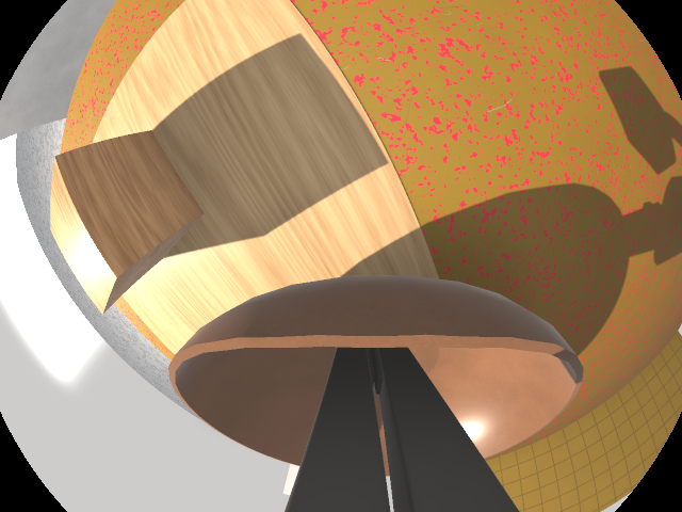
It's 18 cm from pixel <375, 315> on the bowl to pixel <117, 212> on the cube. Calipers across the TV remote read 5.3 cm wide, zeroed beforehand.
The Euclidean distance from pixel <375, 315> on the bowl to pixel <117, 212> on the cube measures 18 cm.
